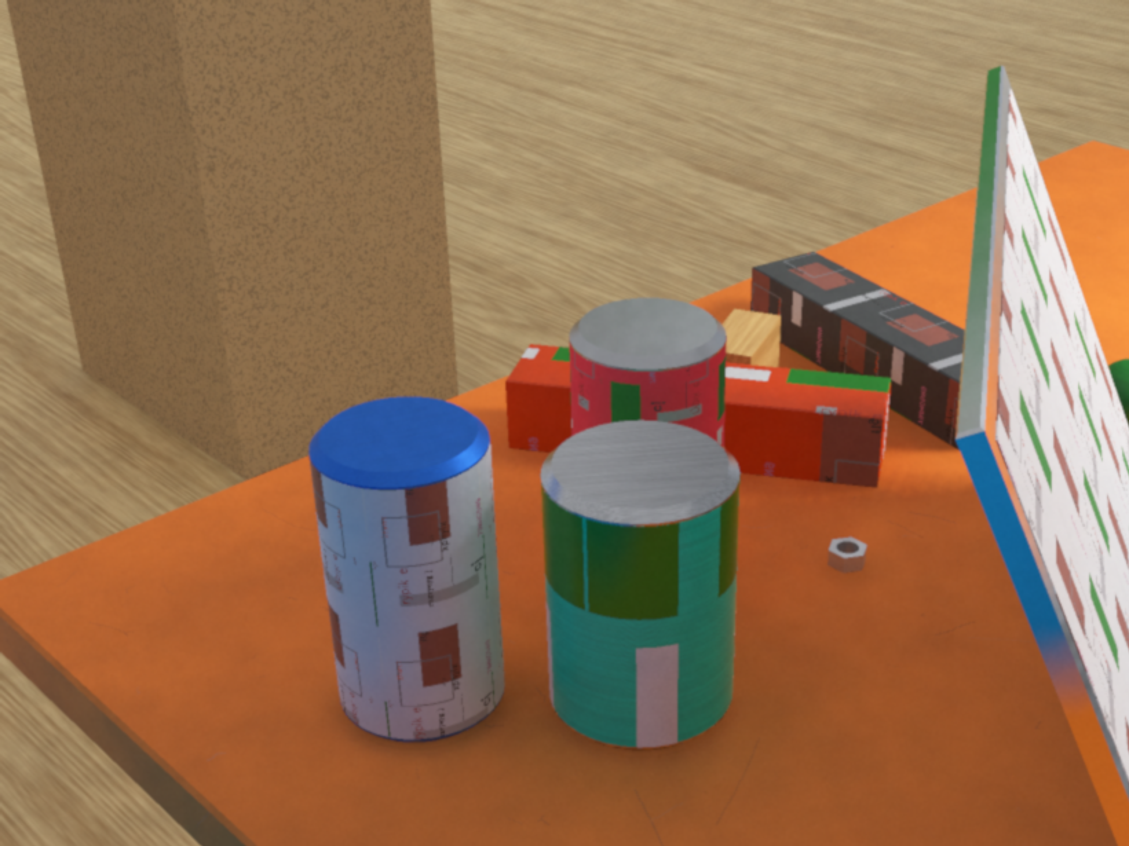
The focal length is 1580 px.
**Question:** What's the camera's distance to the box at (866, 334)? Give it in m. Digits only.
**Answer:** 0.857

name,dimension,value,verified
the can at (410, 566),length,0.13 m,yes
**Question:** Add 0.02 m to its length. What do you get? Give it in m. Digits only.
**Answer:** 0.15

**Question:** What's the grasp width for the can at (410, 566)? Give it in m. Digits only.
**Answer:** 0.062

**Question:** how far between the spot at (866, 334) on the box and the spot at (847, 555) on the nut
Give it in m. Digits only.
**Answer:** 0.178

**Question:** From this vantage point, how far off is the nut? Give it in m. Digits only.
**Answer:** 0.702

